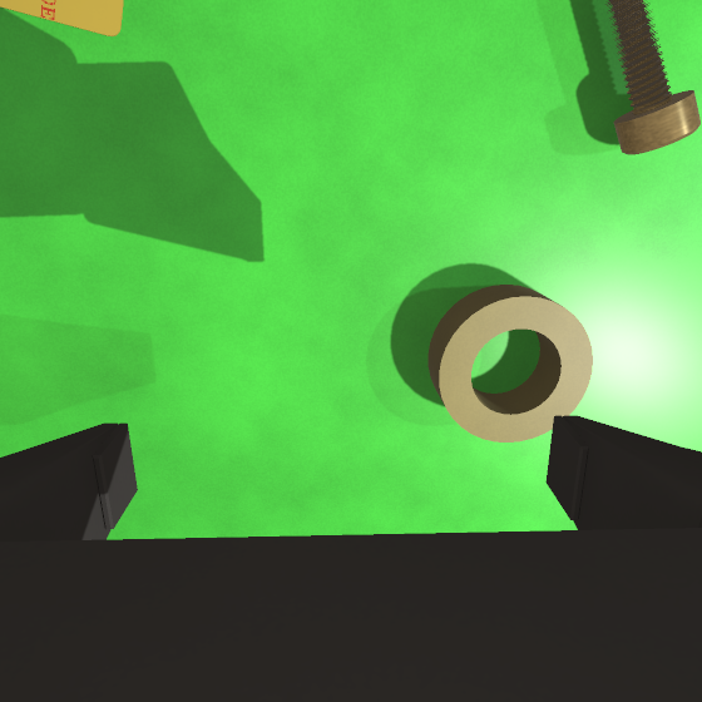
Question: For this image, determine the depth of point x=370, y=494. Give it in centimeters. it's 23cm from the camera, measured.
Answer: 23 centimeters

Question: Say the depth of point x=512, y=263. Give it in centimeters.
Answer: ~20.2 centimeters

